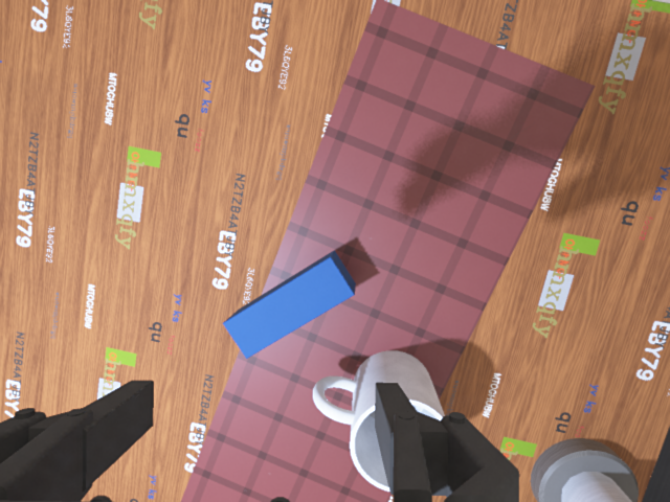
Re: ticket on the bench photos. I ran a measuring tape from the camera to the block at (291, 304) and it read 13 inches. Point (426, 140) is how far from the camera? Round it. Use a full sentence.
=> Point (426, 140) has a depth from the camera of 14 inches.
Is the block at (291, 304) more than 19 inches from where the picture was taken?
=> No.
